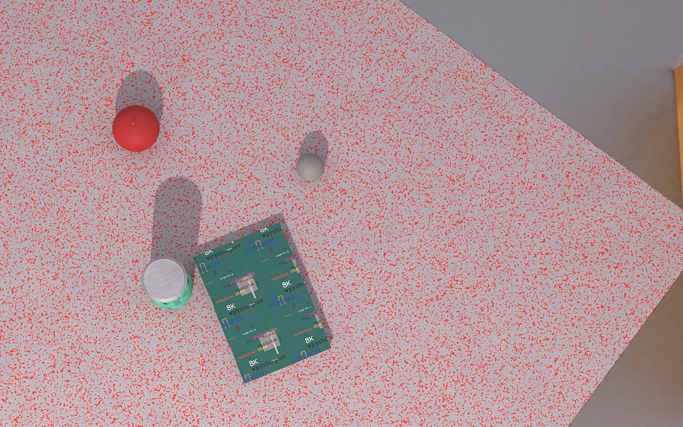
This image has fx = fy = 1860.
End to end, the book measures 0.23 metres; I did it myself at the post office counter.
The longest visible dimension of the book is 0.23 metres.
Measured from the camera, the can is 3.01 metres away.
